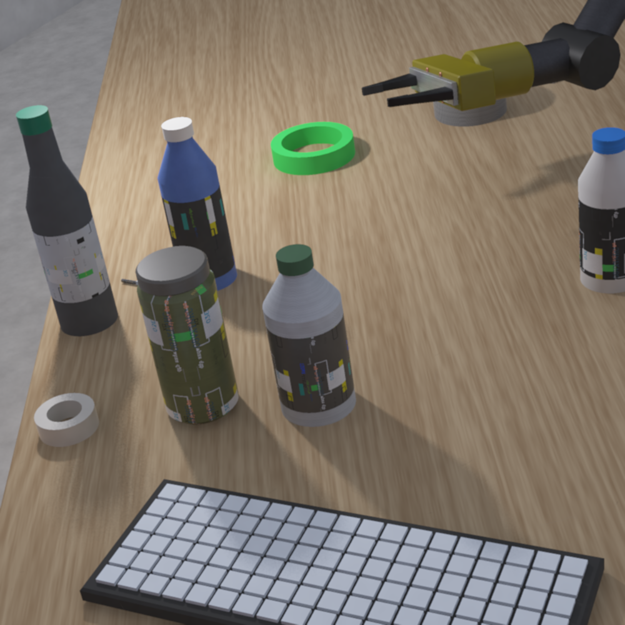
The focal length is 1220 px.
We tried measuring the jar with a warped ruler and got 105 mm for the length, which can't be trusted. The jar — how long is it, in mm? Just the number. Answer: 157
